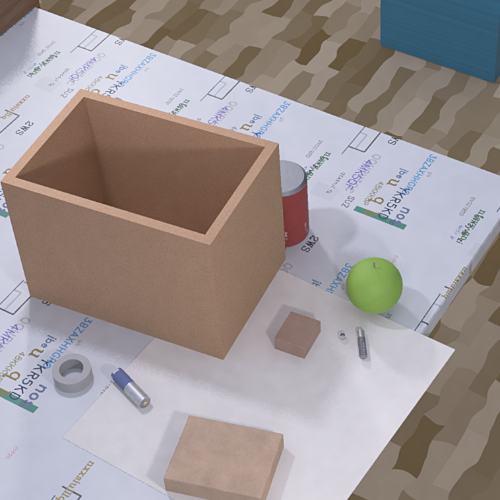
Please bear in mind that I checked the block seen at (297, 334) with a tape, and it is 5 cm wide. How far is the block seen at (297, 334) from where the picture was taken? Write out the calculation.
Actual size = 5.0 cm (your figure)
Edge pixels: (280, 329), (315, 340)
Size in pixels = √((315 − 280)² + (340 − 329)²) = 37 px
Focal length ≈ 1360 px
Depth = focal length × actual size ÷ size in pixels = 1360 × 5.0 ÷ 37 = 183.8 cm
